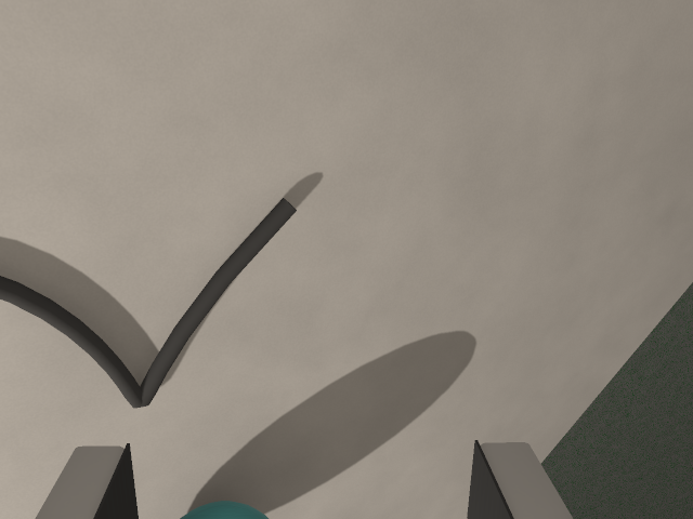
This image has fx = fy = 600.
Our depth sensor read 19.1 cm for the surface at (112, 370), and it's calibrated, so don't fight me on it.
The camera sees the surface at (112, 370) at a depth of 19.1 cm.
